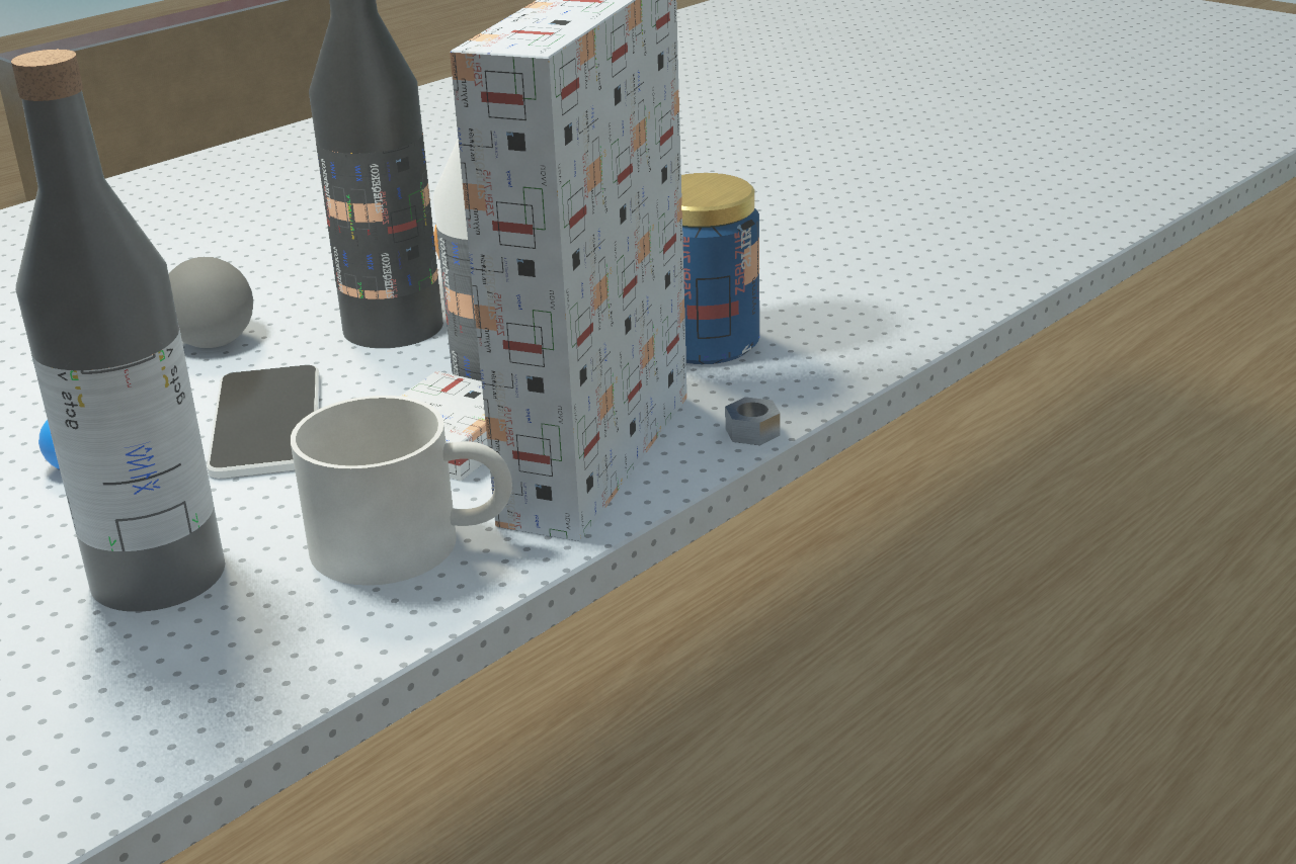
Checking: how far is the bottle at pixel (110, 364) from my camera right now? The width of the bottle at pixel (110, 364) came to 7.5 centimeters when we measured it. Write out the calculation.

Actual span ≈ 7.5 cm, as given
Opposite edges: (29, 347), (176, 311)
Apparent span = √((176 − 29)² + (347 − 311)²) = 151 px
Focal length ≈ 1580 px
Depth = focal length × actual span / apparent span = 1580 × 7.5 / 151 = 78.5 cm
